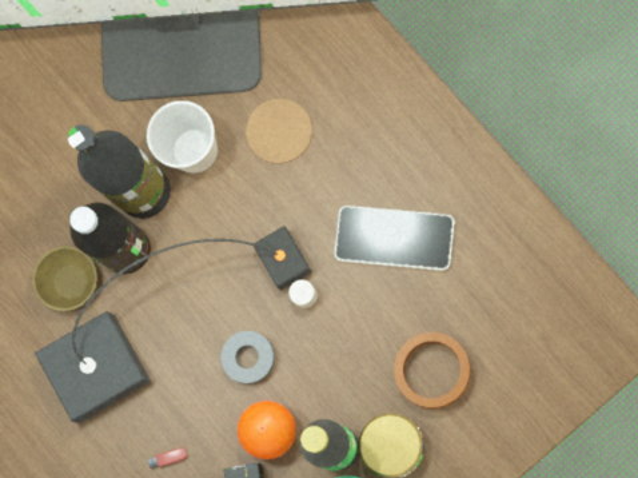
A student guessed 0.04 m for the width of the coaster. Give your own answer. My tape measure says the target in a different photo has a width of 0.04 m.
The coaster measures 0.09 m across.
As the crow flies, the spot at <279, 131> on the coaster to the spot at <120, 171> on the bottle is 0.28 m.
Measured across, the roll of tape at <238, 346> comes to 0.07 m.
